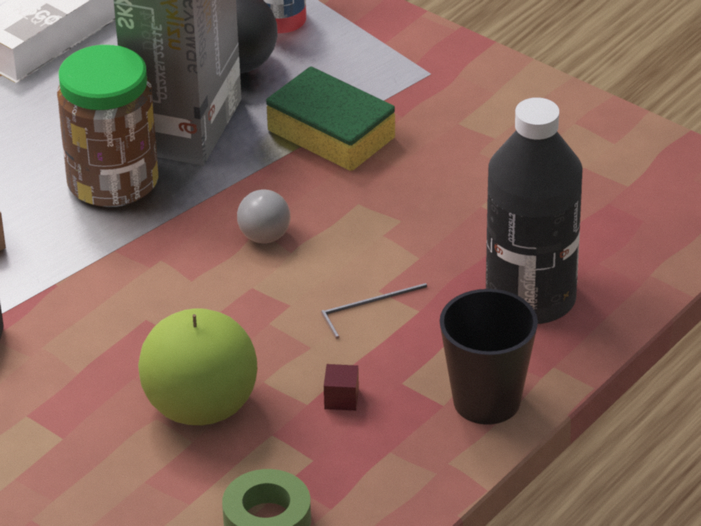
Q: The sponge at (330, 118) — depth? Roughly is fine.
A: 7 feet
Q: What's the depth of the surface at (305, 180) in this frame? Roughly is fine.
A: 7 feet
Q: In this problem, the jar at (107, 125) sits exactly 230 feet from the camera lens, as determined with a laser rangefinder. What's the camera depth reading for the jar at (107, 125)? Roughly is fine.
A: Roughly 7 feet. The 230 feet figure must have the wrong number or unit.
